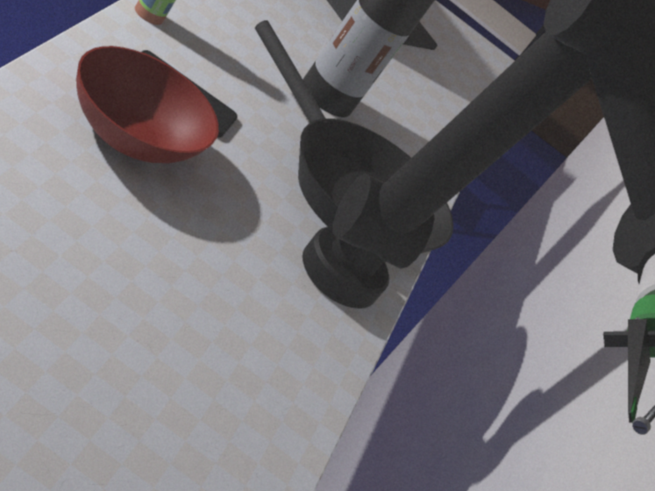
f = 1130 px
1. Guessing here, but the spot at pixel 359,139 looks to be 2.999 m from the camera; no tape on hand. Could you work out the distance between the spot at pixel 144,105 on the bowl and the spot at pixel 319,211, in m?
0.252 m
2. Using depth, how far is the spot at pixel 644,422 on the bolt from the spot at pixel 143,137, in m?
0.77 m
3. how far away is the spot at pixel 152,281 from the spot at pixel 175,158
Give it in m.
0.166 m
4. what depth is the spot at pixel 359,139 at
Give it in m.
1.567 m
